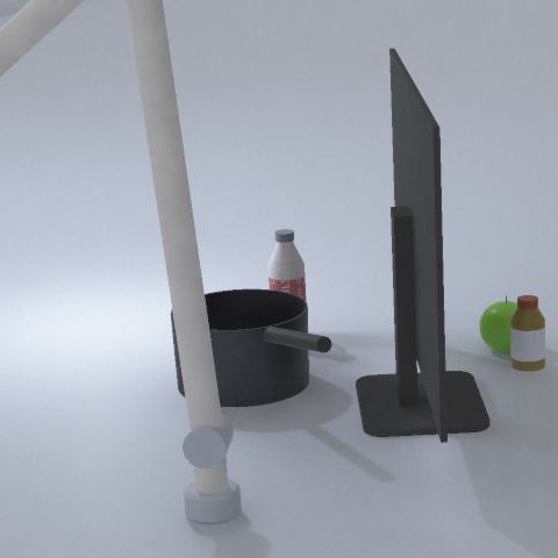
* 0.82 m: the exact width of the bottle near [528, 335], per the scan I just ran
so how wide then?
About 0.05 m, going by the photo. Is 0.82 m a typo?

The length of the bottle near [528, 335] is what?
0.11 m

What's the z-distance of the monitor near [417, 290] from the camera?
2.13 m

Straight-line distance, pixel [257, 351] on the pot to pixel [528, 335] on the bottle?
0.4 m

